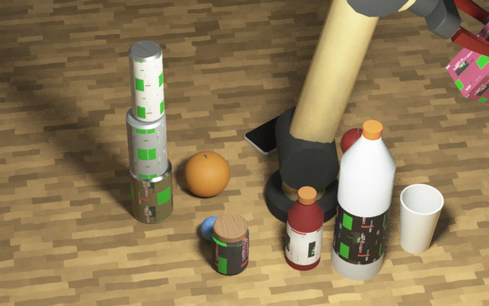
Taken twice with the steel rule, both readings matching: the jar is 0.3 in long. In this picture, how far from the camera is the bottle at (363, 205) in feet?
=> about 6.2 ft
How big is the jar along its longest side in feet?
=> About 0.3 ft, going by the photo. Is 0.3 in a typo?
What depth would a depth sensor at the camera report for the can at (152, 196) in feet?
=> about 6.7 ft
